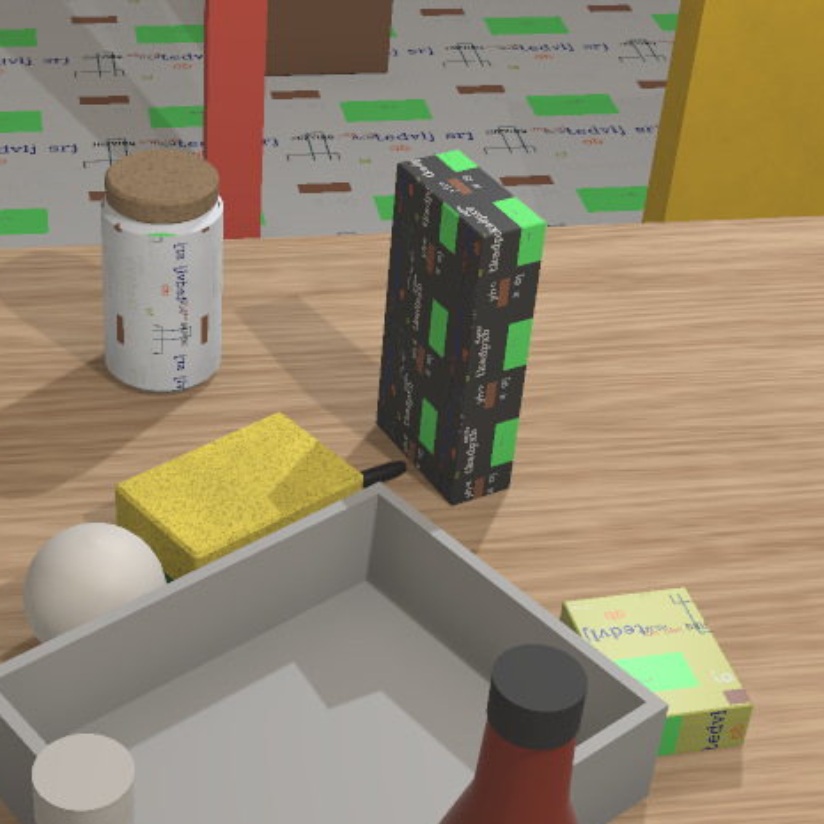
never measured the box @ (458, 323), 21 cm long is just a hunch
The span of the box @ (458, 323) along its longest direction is 18.5 cm.
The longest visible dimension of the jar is 14.3 cm.
